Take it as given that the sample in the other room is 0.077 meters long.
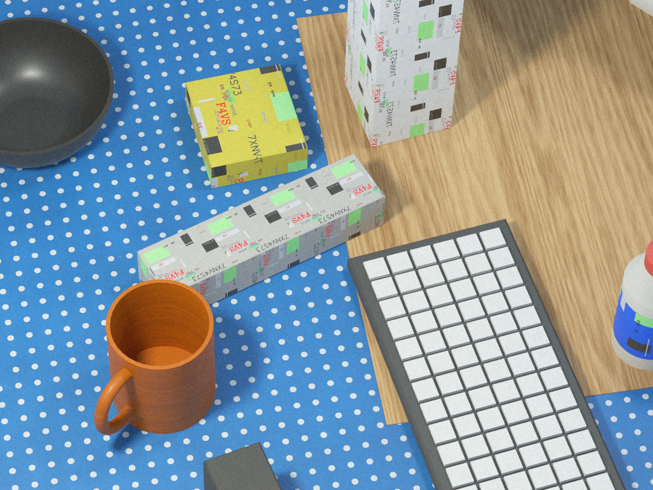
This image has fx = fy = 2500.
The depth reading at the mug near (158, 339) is 1.88 meters.
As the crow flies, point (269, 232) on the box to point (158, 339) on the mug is 0.12 meters.
